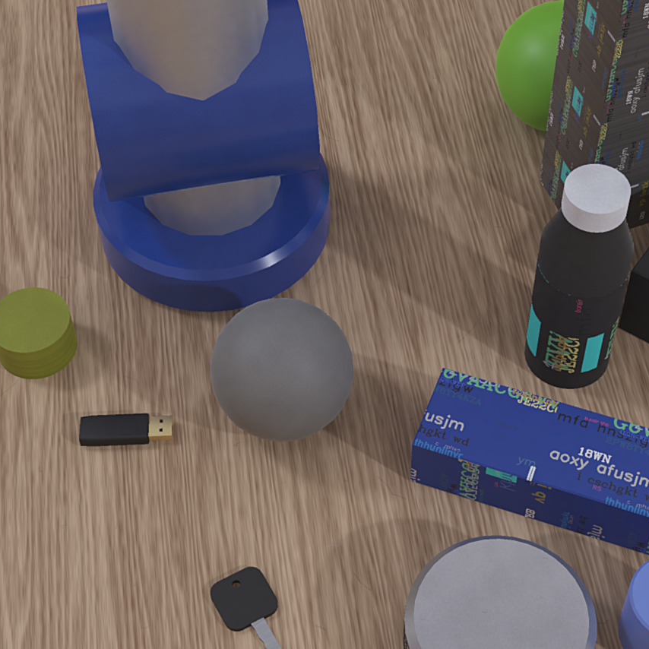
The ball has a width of 69 mm.
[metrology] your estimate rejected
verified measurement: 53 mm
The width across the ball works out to 53 mm.
